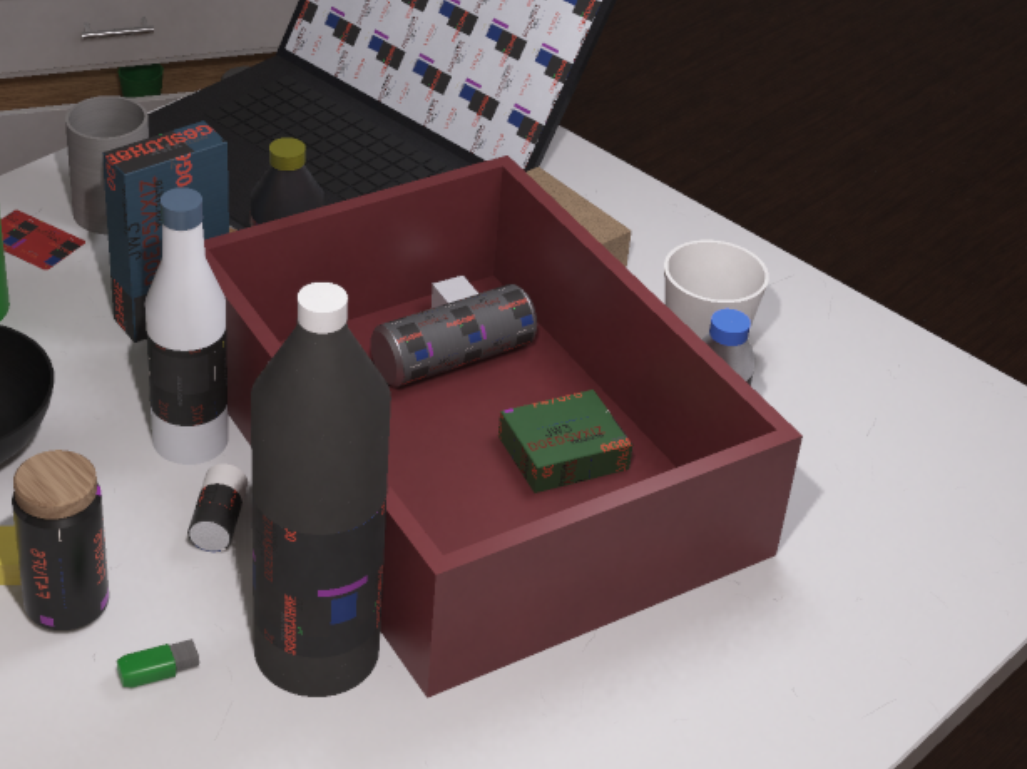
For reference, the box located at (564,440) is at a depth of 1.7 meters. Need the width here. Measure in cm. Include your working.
Distance = 170.0 cm (from the question)
Edge pixels: (508, 454), (619, 427)
Apparent span = √((619 − 508)² + (454 − 427)²) = 114 px
Focal length ≈ 1850 px
Real span = distance × apparent span ÷ focal length = 170.0 × 114 ÷ 1850 = 10.5 cm
